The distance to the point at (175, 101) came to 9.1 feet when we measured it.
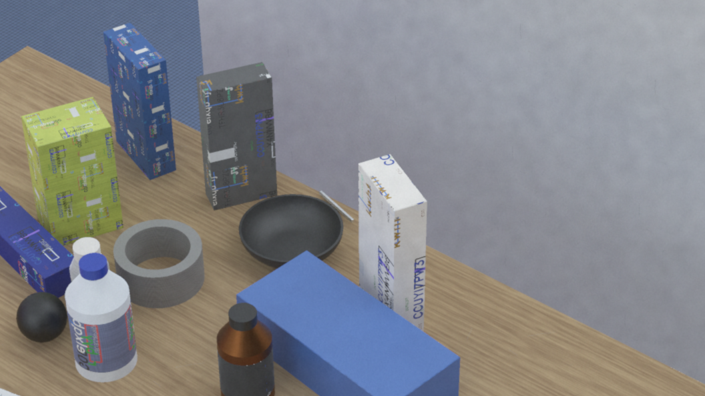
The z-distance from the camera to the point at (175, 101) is 9.1 feet.
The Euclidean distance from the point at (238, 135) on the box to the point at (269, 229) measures 0.3 feet.
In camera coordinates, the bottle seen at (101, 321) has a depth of 4.9 feet.
